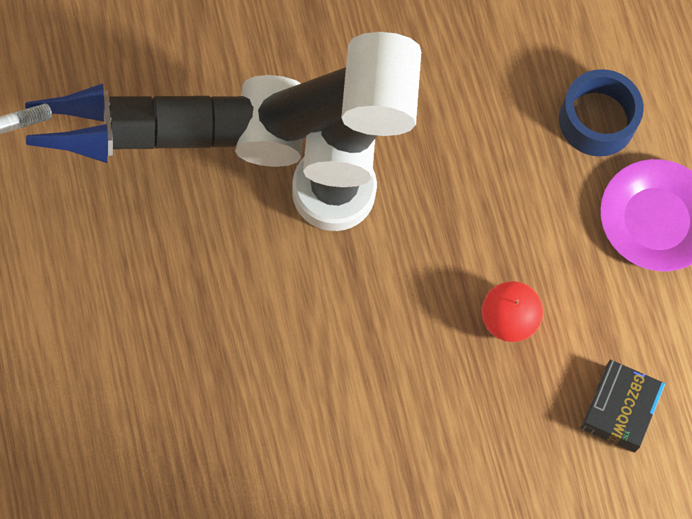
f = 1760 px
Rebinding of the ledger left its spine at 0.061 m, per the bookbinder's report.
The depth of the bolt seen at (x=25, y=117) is 2.02 m.
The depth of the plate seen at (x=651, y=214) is 2.16 m.
